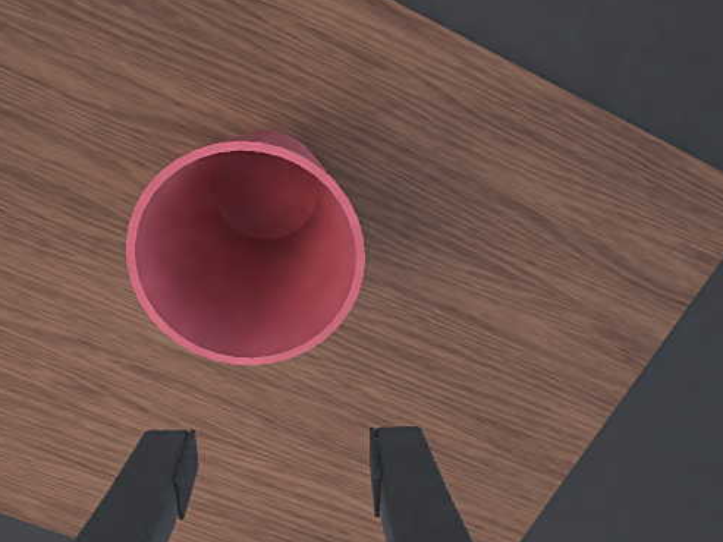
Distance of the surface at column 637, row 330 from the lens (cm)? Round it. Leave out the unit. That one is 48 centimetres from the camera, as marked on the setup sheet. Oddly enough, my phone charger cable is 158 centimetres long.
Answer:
48
